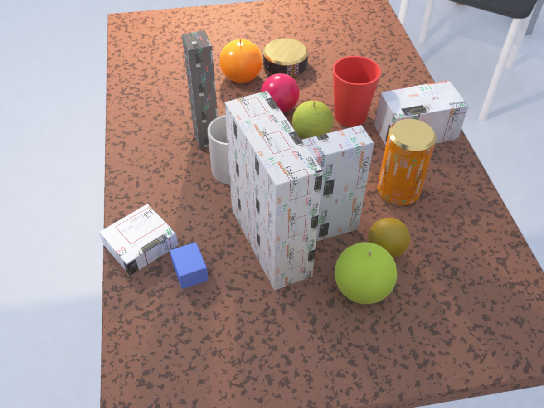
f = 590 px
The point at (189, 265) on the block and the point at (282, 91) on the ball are 36 centimetres apart.
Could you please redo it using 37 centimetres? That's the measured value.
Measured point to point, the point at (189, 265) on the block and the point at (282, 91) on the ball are 37 centimetres apart.
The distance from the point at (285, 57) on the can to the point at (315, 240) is 48 centimetres.
